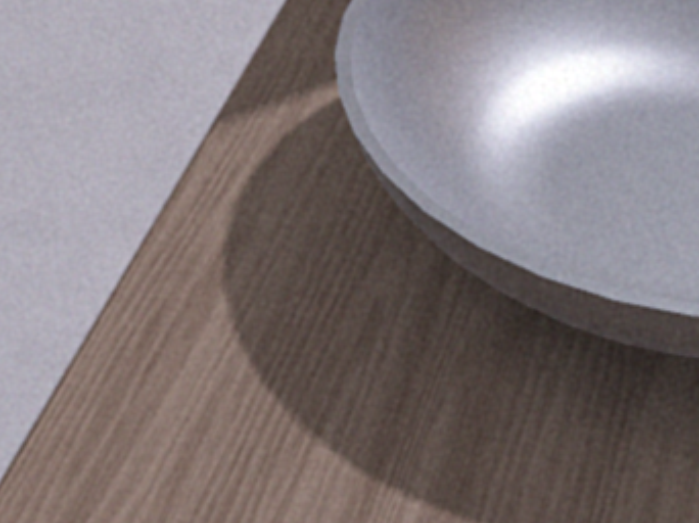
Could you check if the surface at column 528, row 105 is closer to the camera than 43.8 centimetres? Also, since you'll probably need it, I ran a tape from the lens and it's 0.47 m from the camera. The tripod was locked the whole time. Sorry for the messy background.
Nope
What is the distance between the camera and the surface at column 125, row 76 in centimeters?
173.9 centimetres
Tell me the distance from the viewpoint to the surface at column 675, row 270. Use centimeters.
42.7 centimetres
